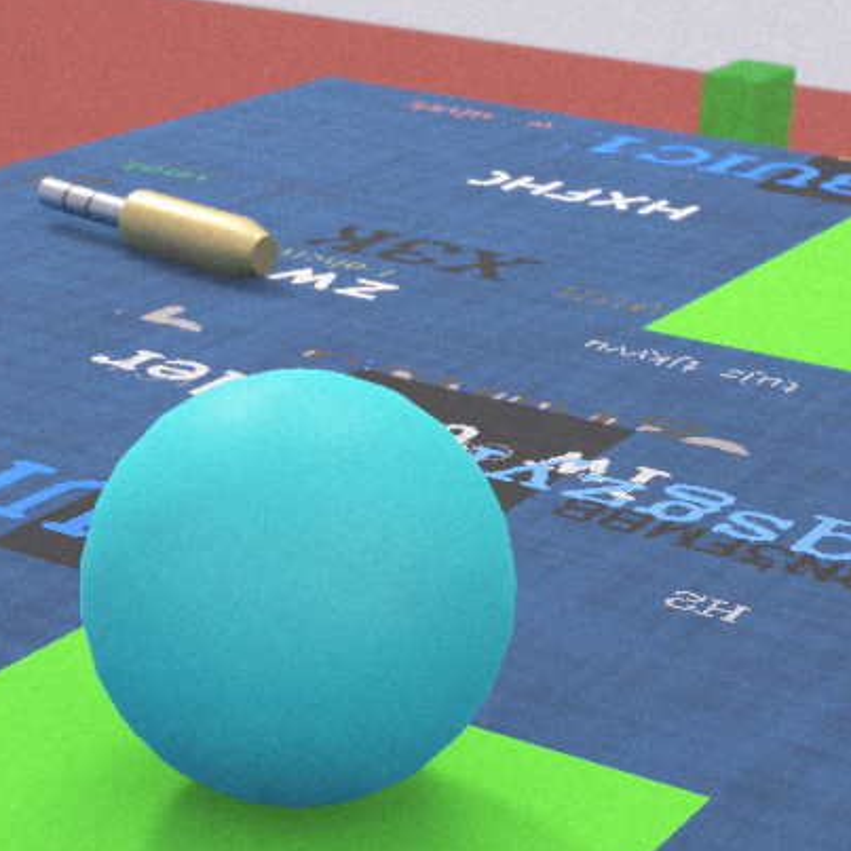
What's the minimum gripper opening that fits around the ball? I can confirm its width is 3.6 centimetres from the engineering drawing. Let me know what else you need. 3.6 centimetres
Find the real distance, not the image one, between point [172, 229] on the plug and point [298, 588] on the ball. 18.7 centimetres
